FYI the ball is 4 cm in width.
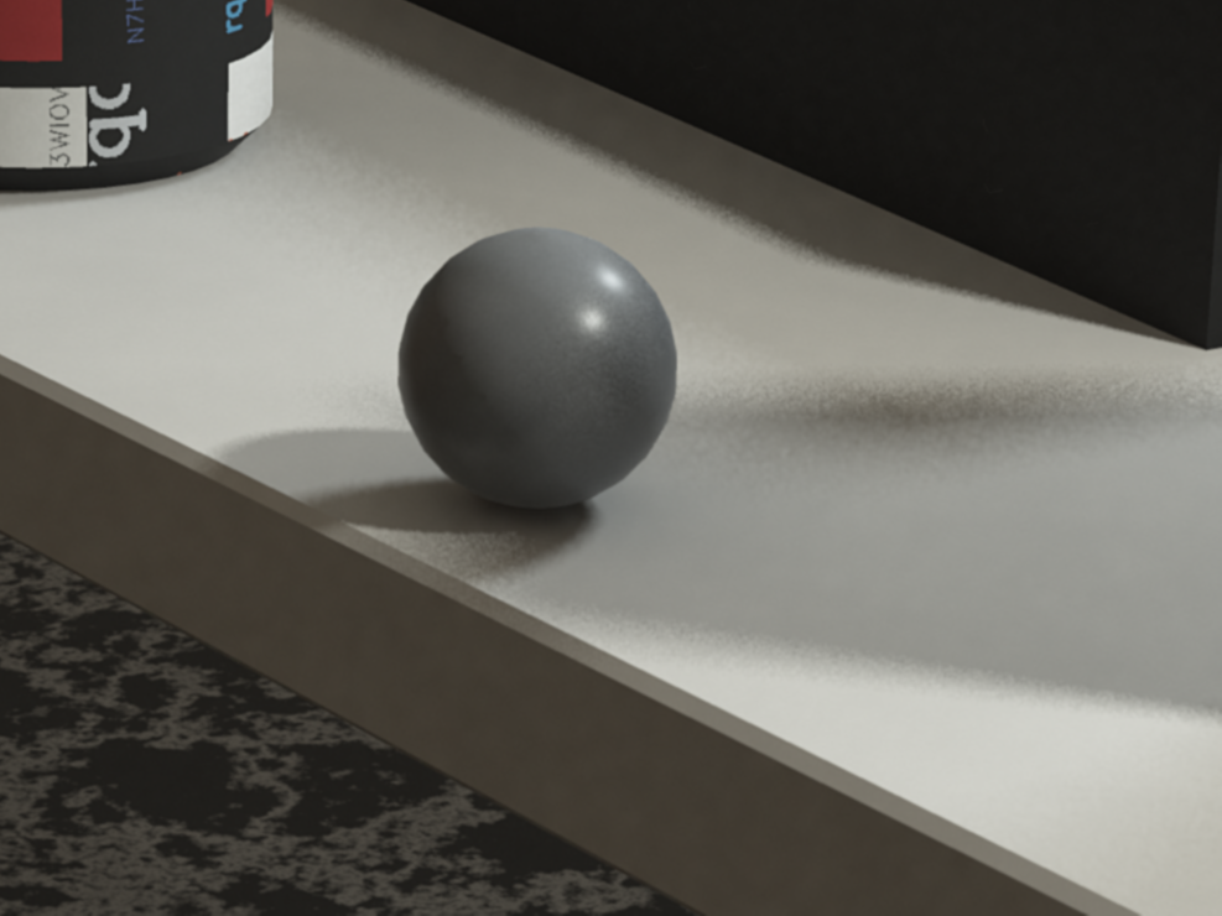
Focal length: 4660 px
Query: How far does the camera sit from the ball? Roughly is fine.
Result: roughly 66 cm
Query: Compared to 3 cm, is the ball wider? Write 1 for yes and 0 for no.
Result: 1
